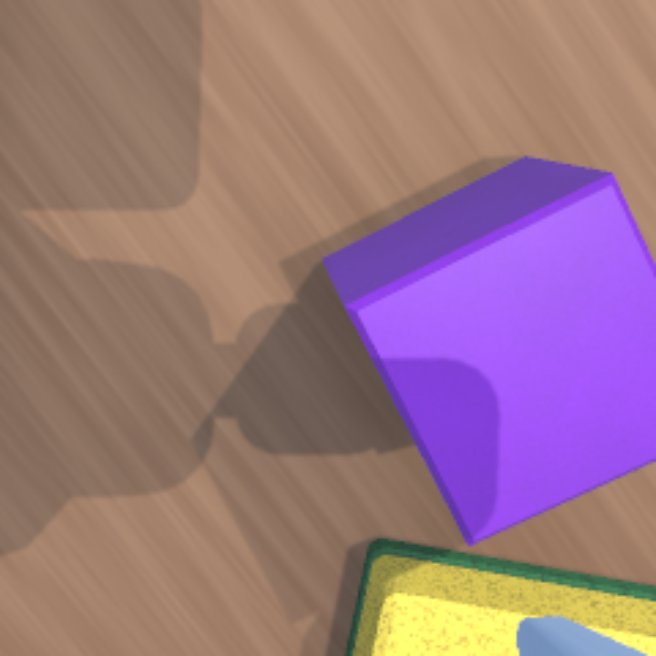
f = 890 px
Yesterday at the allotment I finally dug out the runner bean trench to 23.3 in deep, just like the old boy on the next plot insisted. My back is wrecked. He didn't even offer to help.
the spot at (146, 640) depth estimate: 7.9 in
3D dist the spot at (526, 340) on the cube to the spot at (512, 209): 0.8 in
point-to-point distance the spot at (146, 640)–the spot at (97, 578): 0.7 in
